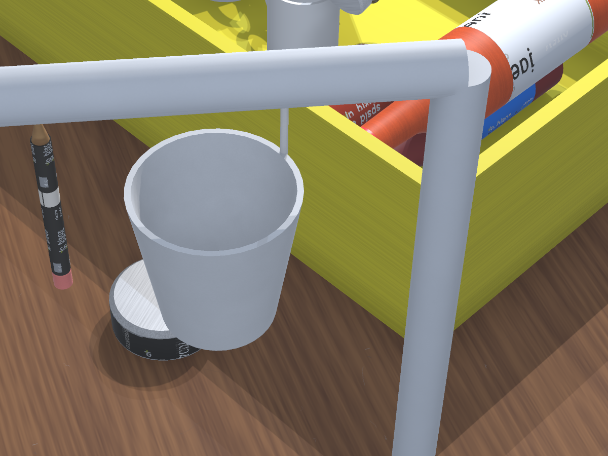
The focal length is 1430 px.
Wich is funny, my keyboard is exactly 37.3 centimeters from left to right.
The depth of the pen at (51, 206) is 66.4 centimeters.
